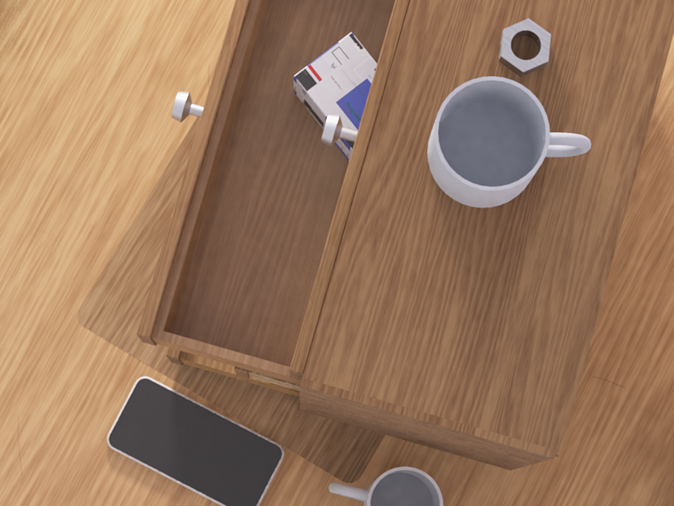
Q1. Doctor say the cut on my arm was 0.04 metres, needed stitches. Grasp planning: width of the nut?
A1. 0.04 metres

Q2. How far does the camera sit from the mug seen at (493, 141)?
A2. 1.78 metres

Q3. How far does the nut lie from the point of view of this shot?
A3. 1.78 metres

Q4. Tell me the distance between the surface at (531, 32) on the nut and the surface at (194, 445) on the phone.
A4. 0.57 metres

